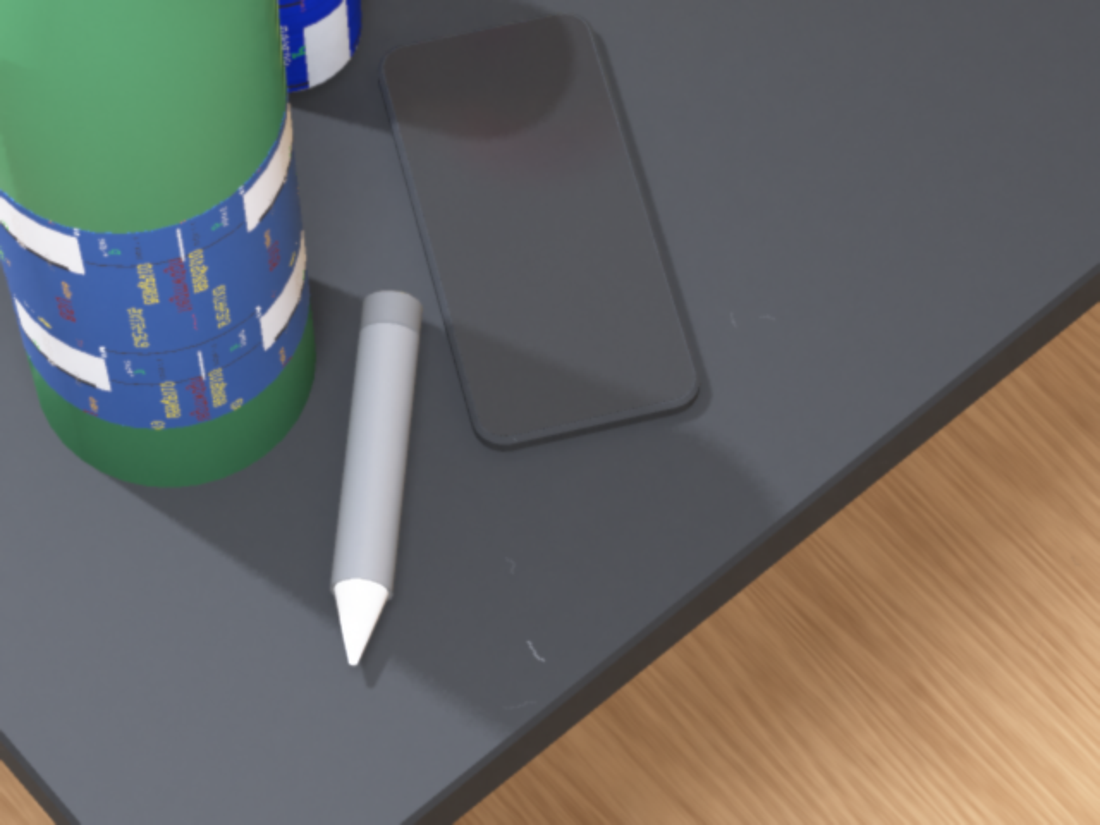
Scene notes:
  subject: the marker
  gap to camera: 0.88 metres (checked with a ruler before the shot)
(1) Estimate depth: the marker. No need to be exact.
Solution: 0.88 metres
